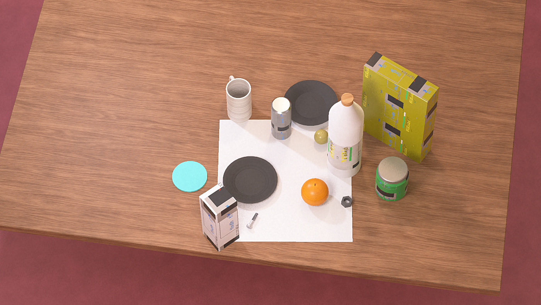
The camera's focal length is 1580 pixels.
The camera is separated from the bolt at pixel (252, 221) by 4.03 metres.
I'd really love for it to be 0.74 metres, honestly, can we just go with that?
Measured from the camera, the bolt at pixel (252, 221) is 4.03 metres away.
